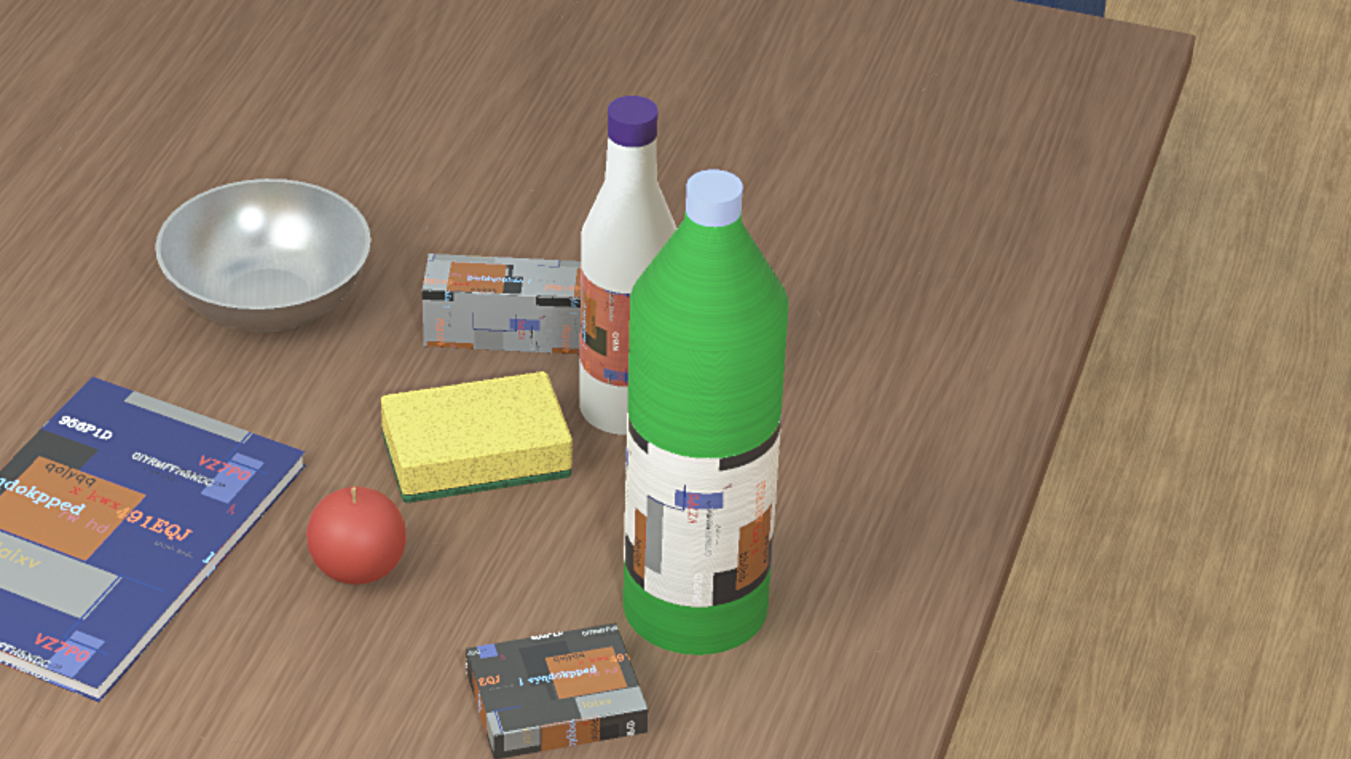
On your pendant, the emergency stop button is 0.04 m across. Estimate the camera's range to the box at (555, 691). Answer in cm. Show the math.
True size ~ 9.4 cm
Edge pixels: (477, 704), (635, 676)
Size in pixels = sqrt((635 - 477)**2 + (704 - 676)**2) = 160 px
Focal length ~ 3090 px
Distance from the camera = focal length * true size / size in pixels = 3090 * 9.4 / 160 = 181.5 cm
